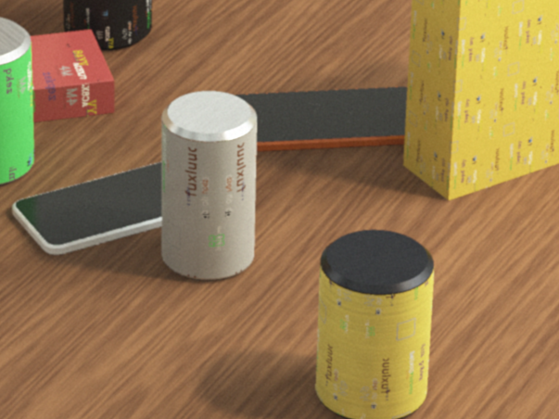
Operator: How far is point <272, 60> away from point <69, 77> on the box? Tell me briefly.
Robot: Straight-line distance, point <69, 77> on the box to point <272, 60>: 18 cm.
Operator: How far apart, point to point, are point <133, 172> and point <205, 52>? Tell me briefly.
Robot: Straight-line distance, point <133, 172> to point <205, 52>: 21 cm.
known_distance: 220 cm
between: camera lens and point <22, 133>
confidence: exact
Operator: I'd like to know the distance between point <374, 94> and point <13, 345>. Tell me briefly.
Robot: Straight-line distance, point <374, 94> to point <13, 345>: 43 cm.
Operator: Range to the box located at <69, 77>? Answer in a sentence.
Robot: The range from the camera to the box located at <69, 77> is 229 cm.
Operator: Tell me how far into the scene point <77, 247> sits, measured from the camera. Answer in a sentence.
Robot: Point <77, 247> sits 214 cm from the camera.
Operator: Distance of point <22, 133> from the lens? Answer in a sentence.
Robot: Point <22, 133> sits 220 cm from the camera.
